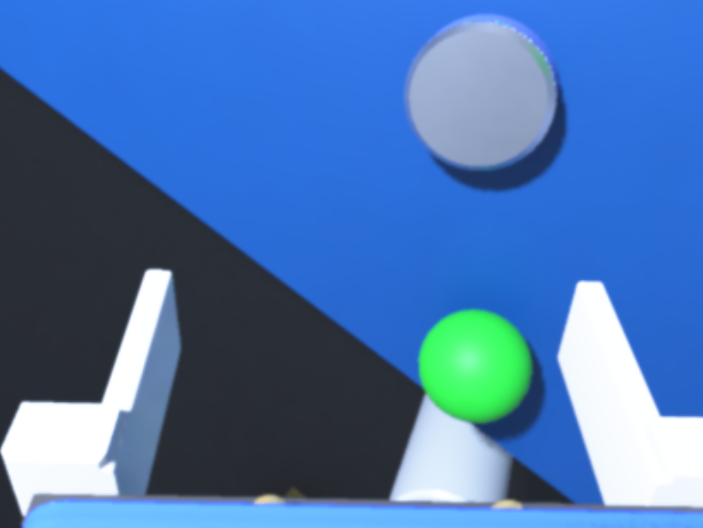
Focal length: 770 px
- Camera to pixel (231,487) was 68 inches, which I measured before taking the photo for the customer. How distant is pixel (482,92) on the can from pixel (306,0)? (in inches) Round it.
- 4 inches
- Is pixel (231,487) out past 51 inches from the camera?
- Yep
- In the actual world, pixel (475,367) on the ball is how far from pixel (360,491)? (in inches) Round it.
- 50 inches
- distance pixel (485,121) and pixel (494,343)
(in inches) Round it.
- 5 inches
